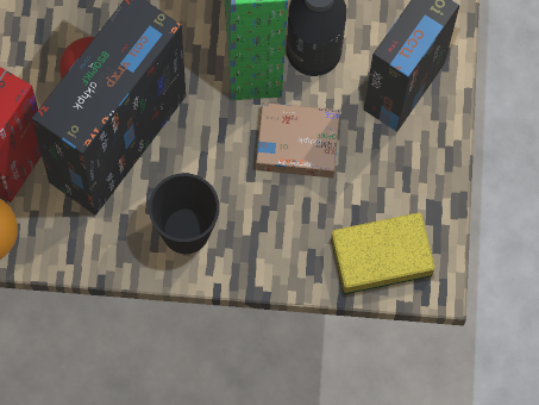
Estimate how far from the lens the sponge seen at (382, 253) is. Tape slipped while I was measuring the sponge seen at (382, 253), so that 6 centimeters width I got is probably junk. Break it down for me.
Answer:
Real size ≈ 6.5 cm
Opposite edges: (376, 222), (389, 285)
Size in pixels = √((389 − 376)² + (285 − 222)²) = 64 px
Focal length ≈ 2260 px
Distance from the camera = focal length × real size / size in pixels = 2260 × 6.5 / 64 = 229.5 cm
